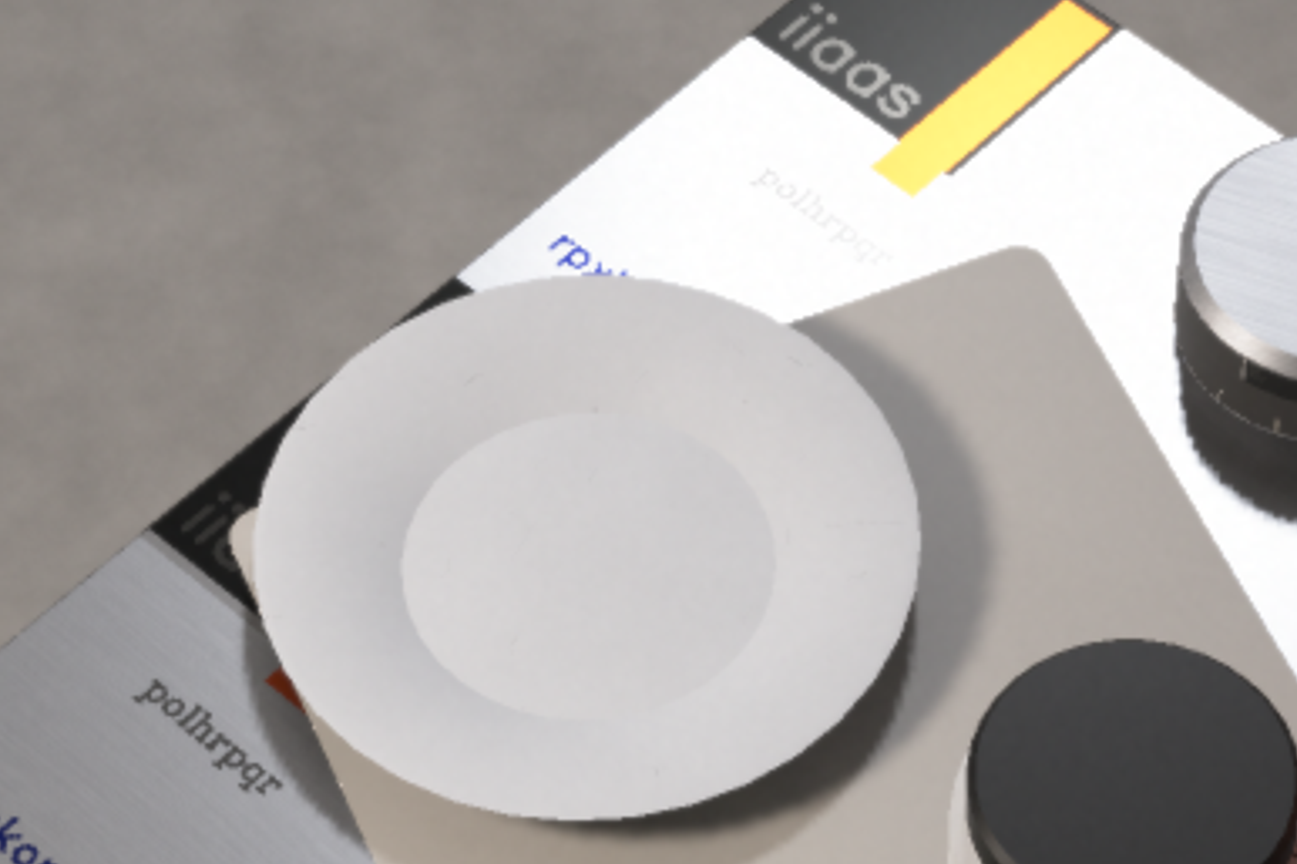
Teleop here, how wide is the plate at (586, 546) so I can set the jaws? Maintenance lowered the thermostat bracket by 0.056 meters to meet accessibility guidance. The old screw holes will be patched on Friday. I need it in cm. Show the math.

Depth ≈ 130.2 cm
Edge pixels: (257, 546), (918, 546)
Size in pixels = 918 - 257 = 661 px
Focal length ≈ 5030 px
Physical size = depth * size in pixels / focal length = 130.2 * 661 / 5030 = 17.1 cm
